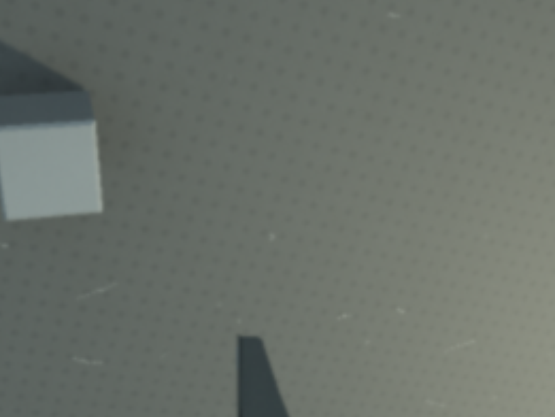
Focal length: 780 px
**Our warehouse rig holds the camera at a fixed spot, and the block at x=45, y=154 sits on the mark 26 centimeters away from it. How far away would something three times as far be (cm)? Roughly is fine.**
78

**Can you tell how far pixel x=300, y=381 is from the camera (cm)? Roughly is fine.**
38

